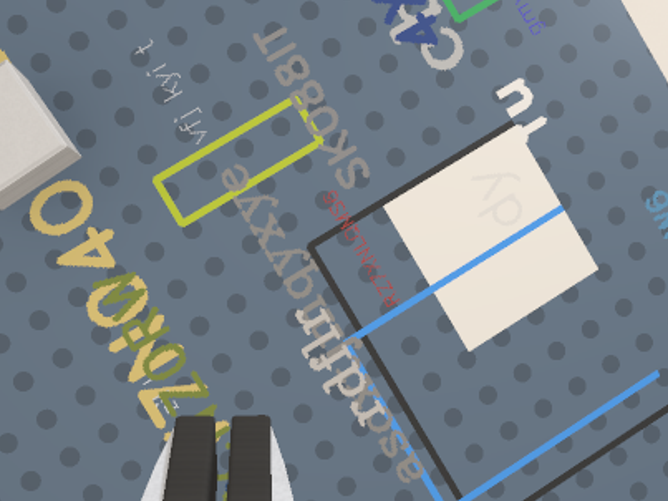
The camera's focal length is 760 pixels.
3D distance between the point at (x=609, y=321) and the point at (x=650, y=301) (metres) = 0.016
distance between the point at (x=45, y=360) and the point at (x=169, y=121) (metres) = 0.084
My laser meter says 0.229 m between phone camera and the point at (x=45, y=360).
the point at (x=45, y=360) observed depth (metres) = 0.229
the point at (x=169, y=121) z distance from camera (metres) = 0.235
